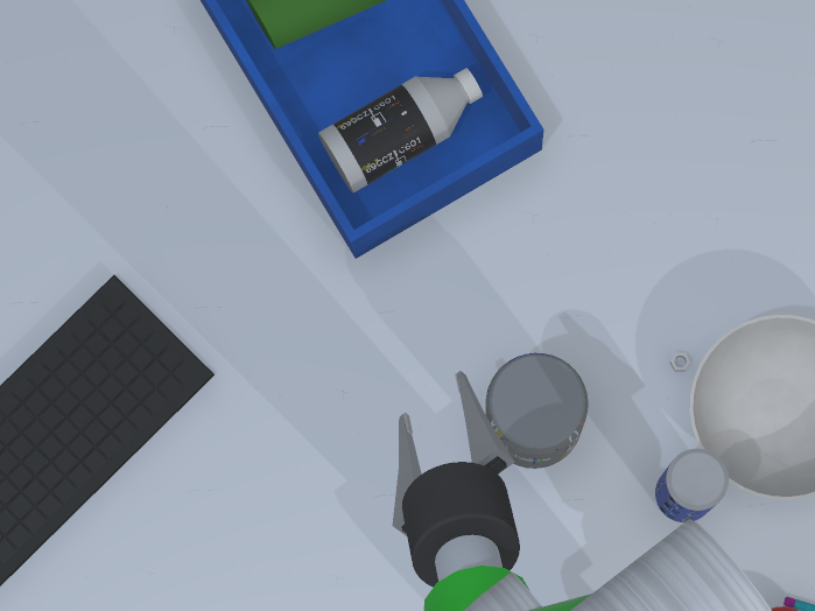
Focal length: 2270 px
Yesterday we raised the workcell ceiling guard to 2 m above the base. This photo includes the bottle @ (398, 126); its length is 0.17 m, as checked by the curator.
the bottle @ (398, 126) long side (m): 0.17
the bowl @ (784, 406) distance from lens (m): 2.34
